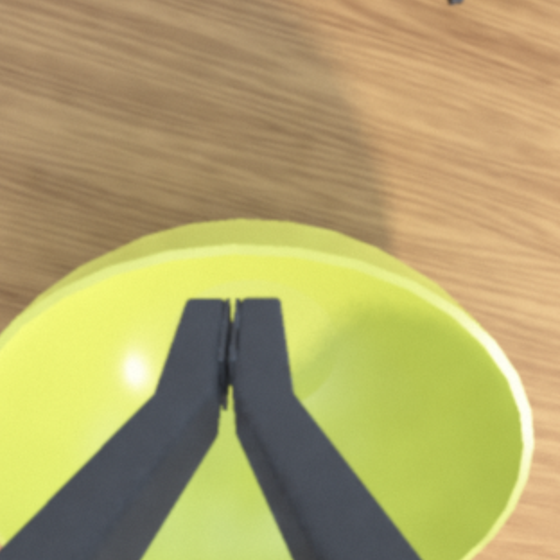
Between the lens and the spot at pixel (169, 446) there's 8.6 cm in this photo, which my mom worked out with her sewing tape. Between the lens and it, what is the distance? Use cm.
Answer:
8.6
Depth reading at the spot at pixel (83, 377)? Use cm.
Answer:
23.9
